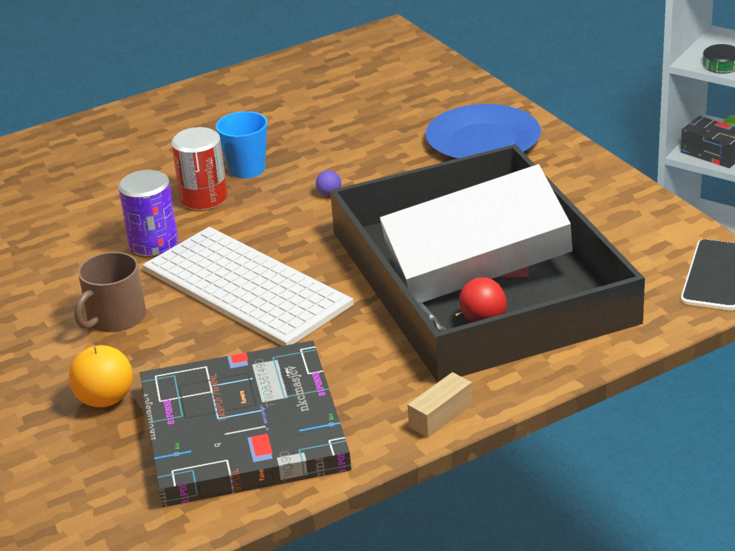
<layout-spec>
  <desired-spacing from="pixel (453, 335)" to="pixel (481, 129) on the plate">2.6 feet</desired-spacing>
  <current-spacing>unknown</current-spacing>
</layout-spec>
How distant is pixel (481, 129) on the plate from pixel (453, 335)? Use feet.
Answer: 2.2 feet
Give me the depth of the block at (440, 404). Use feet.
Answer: 6.4 feet
